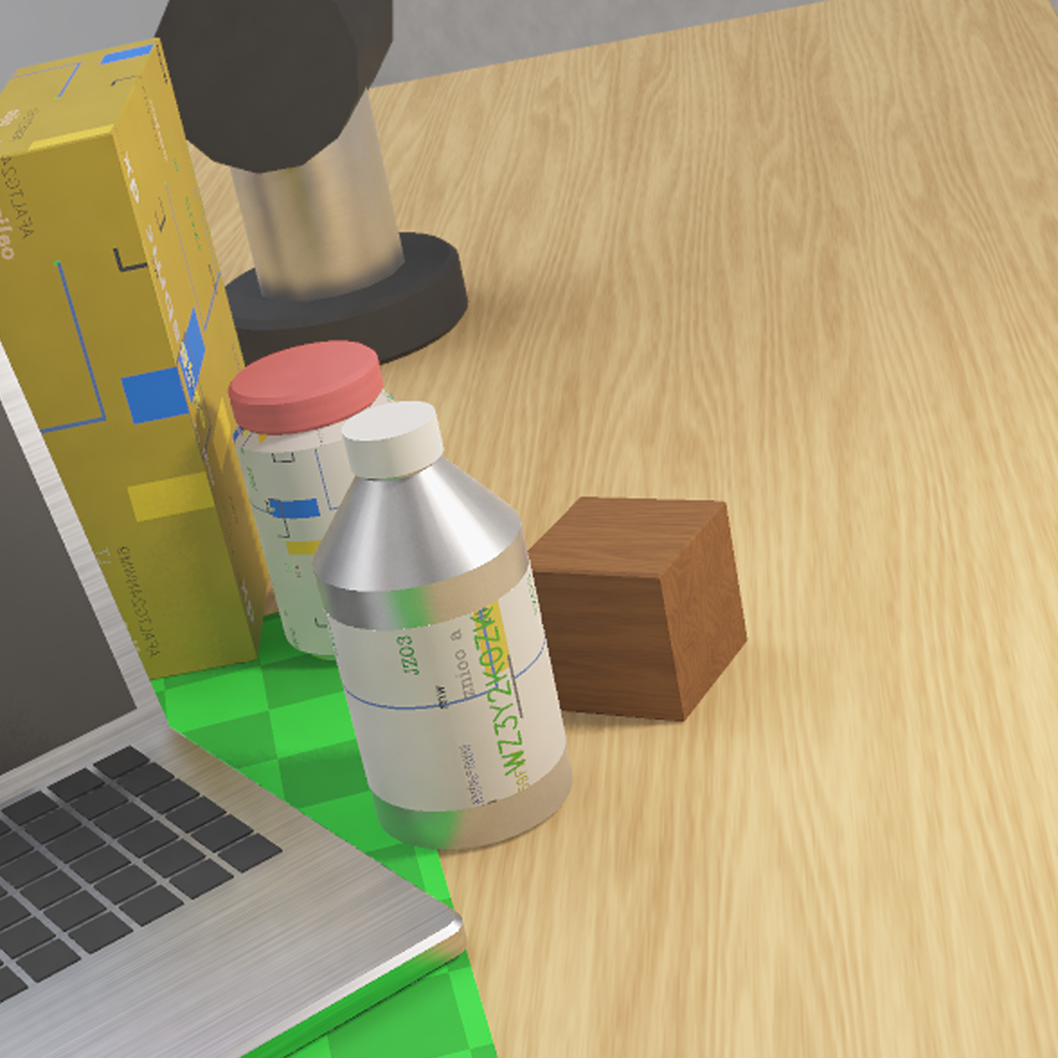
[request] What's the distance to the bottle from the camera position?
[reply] I'd estimate 26.8 inches.
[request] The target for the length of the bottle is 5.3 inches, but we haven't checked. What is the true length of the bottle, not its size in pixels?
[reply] 5.8 inches end to end.
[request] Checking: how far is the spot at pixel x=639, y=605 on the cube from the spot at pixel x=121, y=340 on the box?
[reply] The distance is about 8.7 inches.
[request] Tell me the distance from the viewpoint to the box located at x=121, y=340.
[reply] Around 31.9 inches.
